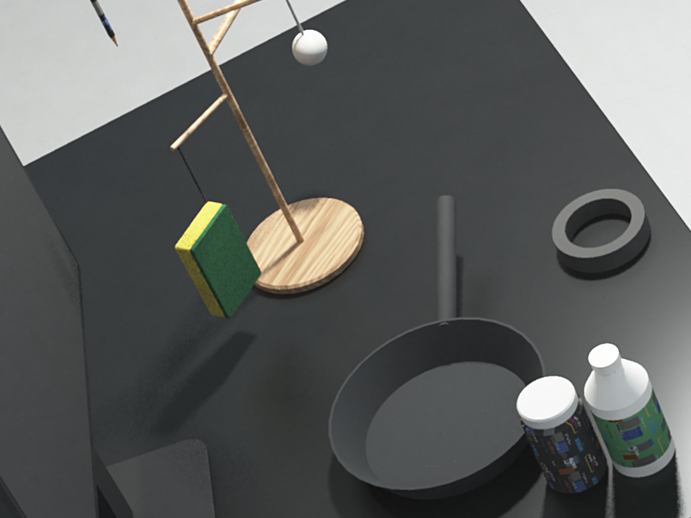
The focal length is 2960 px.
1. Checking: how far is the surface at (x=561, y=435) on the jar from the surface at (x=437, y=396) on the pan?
0.26 meters.
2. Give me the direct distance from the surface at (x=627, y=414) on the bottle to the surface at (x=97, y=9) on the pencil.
0.77 meters.
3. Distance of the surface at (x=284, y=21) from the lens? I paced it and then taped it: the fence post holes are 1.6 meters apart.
4.93 meters.
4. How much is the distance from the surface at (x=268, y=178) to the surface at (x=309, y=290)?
0.14 meters.
